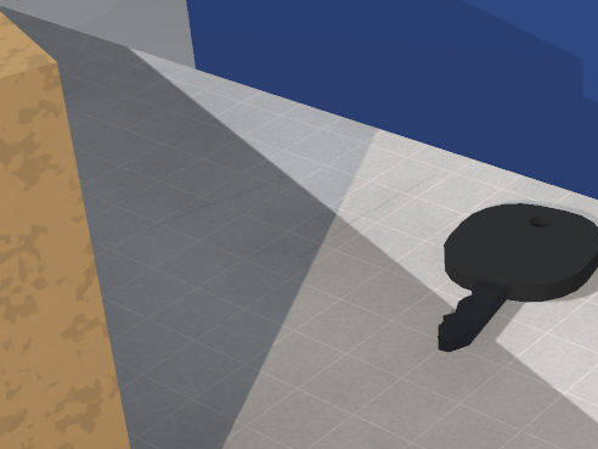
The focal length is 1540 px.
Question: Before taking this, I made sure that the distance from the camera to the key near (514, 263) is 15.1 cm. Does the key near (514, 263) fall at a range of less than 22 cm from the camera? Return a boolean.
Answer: True

